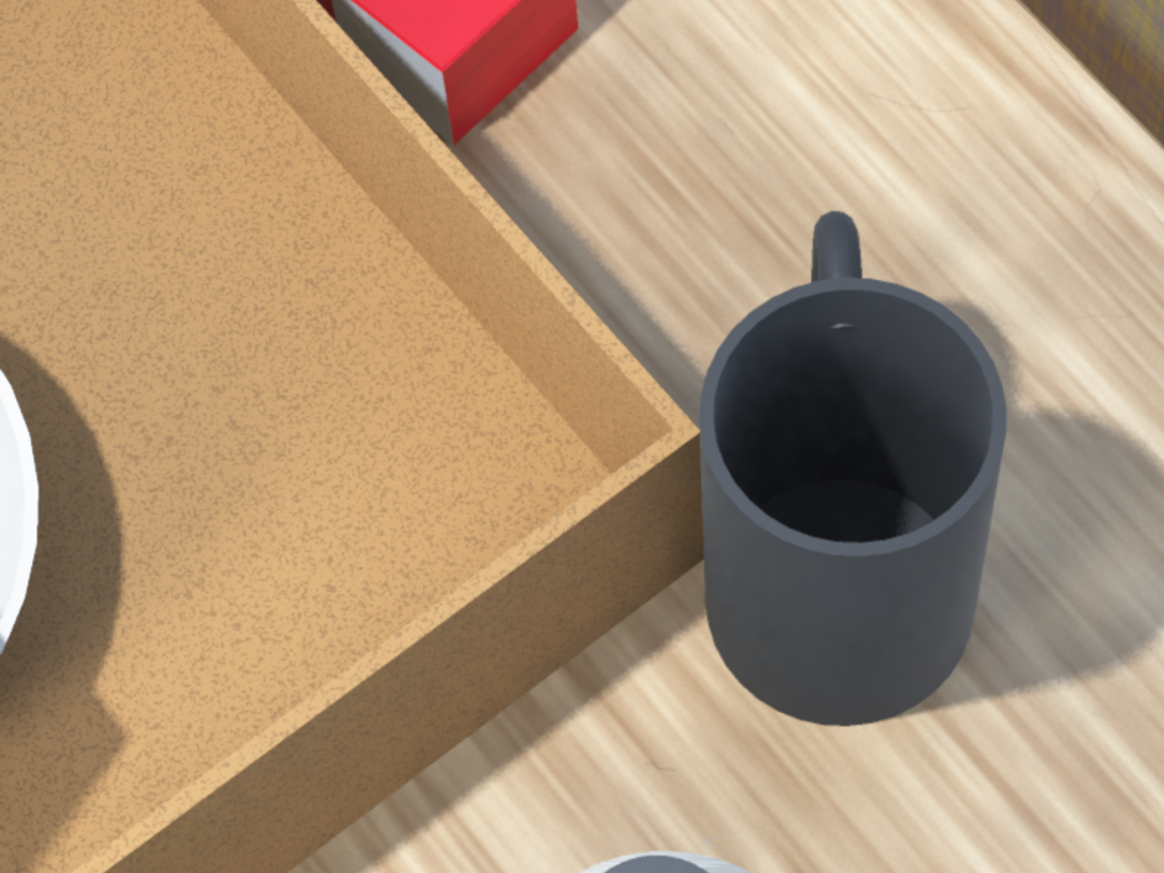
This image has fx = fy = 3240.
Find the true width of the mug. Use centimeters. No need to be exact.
Approximately 6cm
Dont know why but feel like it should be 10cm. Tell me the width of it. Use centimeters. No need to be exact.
Approximately 6cm
